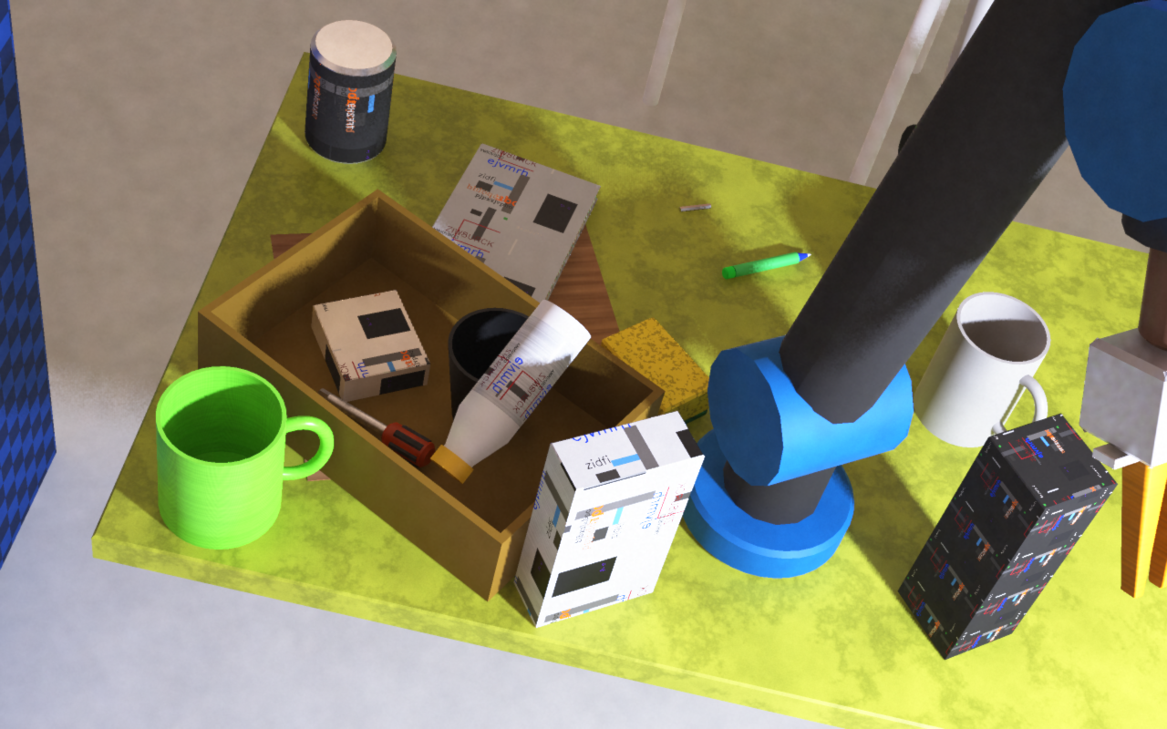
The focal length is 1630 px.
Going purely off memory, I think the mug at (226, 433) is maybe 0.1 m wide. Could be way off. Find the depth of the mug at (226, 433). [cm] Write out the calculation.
True size ≈ 11.5 cm
Edge pixels: (159, 401), (280, 504)
Apparent size = sqrt((280 - 159)^2 + (504 - 401)^2) = 159 px
Distance from the camera = focal length * true size / apparent size = 1630 * 11.5 / 159 = 117.9 cm
